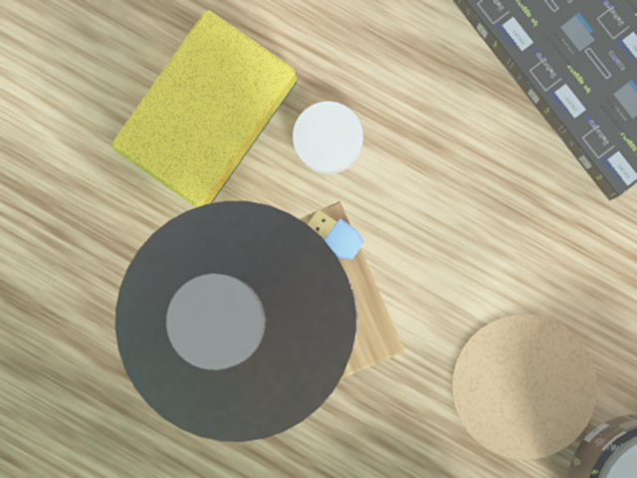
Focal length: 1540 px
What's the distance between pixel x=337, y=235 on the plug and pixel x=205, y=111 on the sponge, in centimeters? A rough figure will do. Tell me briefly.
Roughly 19 cm.
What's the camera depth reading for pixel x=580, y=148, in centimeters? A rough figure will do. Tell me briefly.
Around 93 cm.
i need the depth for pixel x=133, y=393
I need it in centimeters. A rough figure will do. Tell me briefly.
I'd say 97 cm.
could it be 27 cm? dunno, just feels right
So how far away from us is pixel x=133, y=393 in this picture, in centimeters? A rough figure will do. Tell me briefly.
The camera is 97 cm from pixel x=133, y=393.
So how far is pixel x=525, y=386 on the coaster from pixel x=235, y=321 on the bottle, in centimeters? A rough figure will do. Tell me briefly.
~50 cm
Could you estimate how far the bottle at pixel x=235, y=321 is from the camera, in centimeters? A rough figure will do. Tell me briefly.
Close to 48 cm.
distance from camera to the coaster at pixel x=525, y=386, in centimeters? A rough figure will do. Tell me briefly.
Around 96 cm.
